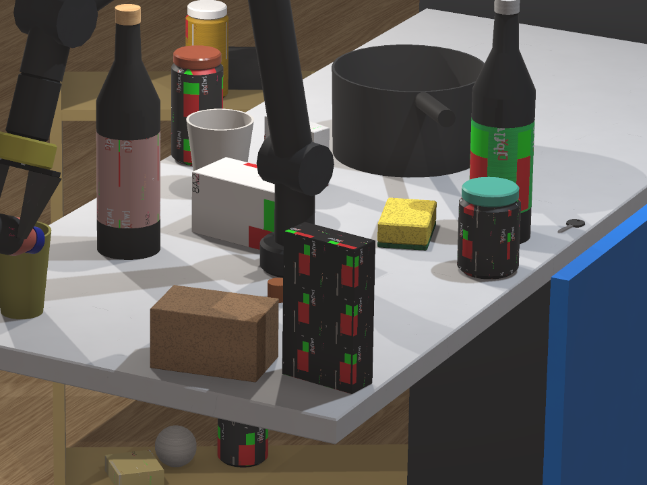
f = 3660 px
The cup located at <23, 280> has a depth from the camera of 414 cm.
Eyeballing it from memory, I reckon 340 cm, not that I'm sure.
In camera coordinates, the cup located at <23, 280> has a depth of 414 cm.
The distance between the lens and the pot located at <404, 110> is 460 cm.
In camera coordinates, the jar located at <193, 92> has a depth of 463 cm.
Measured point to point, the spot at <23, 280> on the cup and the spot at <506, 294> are 57 cm apart.
